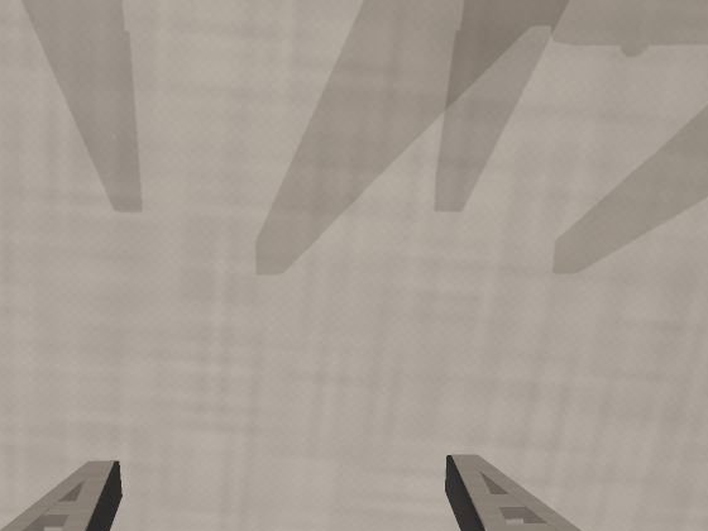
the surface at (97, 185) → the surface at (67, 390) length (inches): 1.9
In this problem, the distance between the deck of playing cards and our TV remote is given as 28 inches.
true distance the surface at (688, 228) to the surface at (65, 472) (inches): 6
